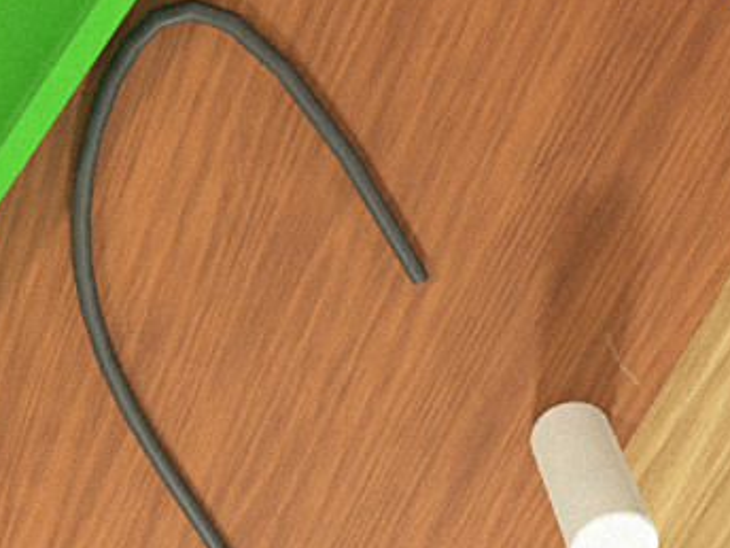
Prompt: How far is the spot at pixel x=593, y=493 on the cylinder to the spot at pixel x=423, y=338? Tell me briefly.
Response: Just about 70 mm.

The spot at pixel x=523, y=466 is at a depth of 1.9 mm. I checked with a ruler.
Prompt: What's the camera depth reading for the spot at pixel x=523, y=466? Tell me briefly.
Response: About 481 mm, going by the photo. Is 1.9 mm a typo?

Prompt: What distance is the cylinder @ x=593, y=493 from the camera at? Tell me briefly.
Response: That's 430 mm.

